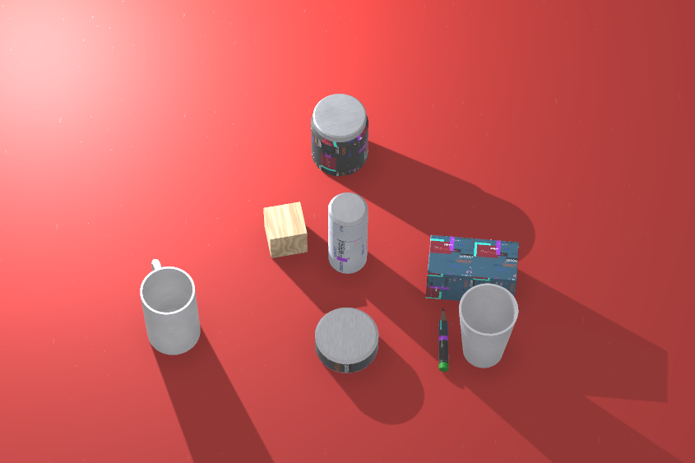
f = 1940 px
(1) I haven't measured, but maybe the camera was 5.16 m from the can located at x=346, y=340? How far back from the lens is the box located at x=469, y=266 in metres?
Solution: 2.59
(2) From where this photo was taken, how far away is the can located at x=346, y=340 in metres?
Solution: 2.57
